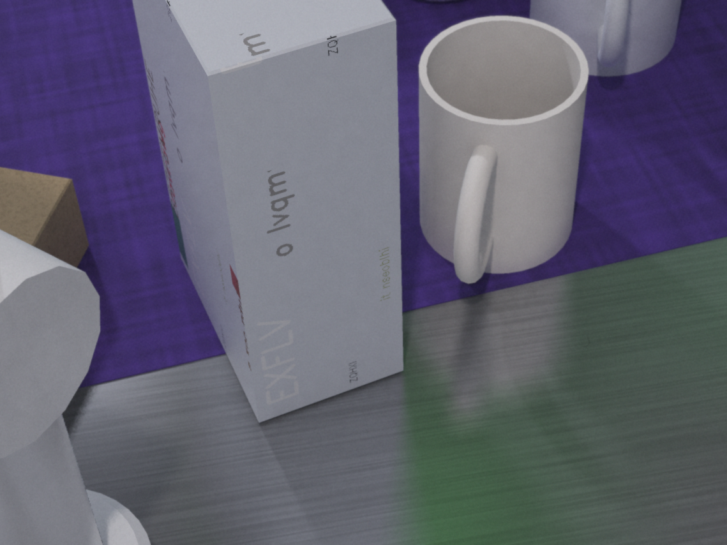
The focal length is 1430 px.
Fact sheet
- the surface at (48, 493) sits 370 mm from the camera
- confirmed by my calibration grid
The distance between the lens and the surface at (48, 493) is 370 mm.
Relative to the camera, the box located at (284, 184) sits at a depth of 417 mm.
